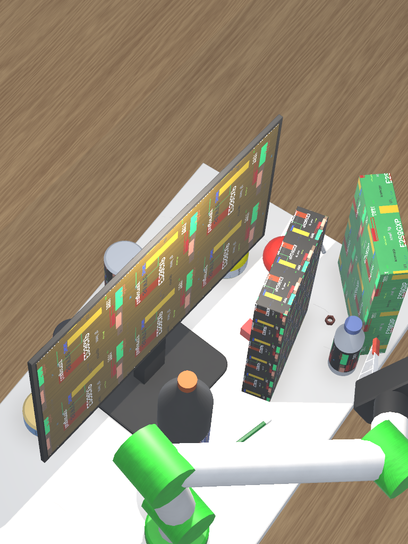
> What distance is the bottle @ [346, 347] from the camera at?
7.9ft
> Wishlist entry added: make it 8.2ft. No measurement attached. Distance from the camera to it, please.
7.9ft
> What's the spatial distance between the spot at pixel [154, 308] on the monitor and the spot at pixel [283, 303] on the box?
0.7ft
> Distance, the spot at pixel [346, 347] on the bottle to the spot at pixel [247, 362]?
0.6ft
